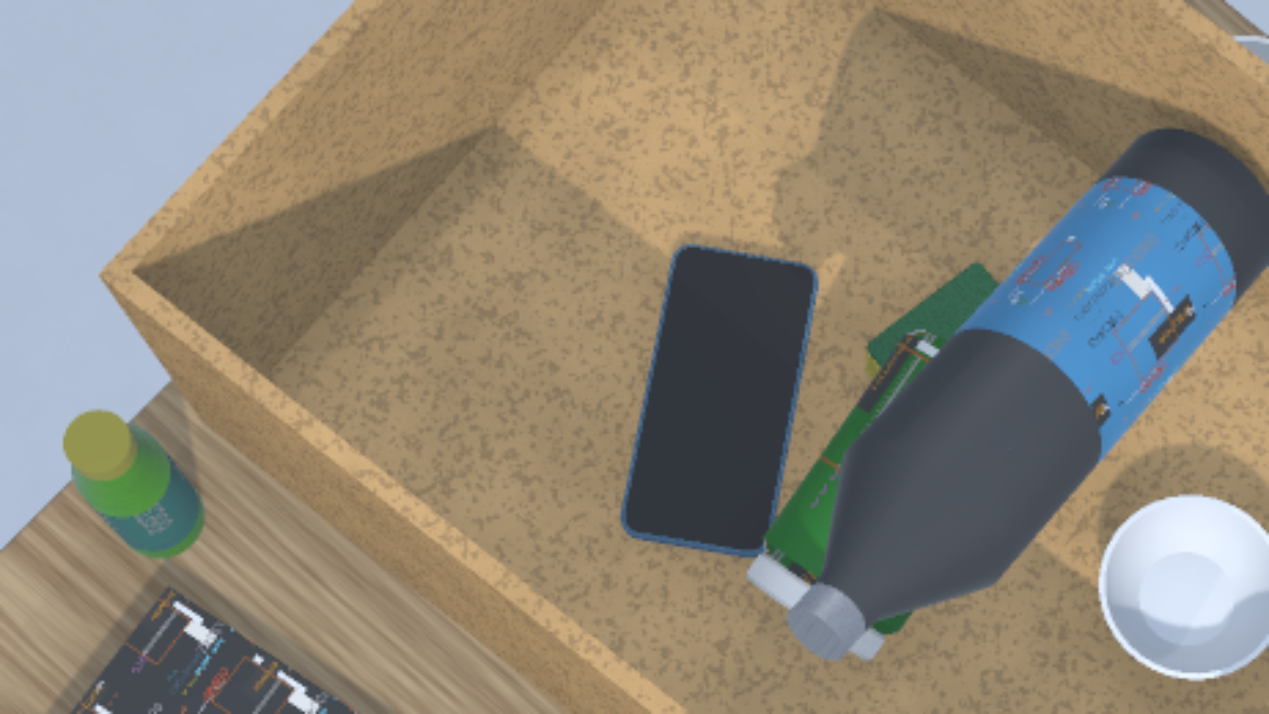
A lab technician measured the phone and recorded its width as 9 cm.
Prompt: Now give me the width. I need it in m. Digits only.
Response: 0.09

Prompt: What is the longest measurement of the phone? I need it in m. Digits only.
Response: 0.19

